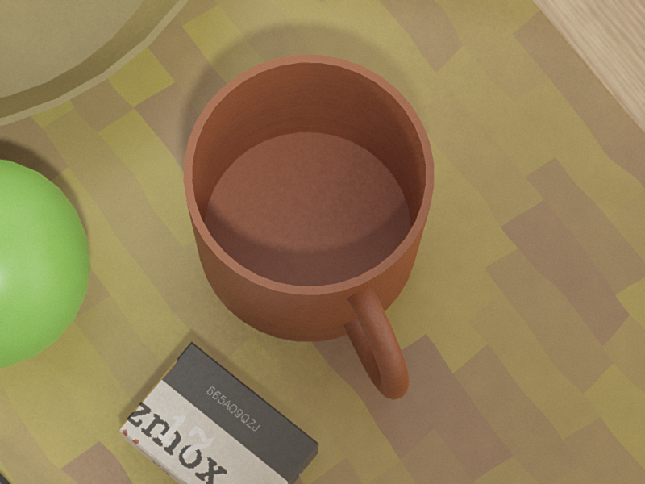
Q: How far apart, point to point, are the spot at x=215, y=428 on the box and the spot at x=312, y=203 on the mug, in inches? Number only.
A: 4.1
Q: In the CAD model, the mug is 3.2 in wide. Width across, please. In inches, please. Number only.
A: 3.2
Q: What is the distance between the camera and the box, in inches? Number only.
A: 24.2
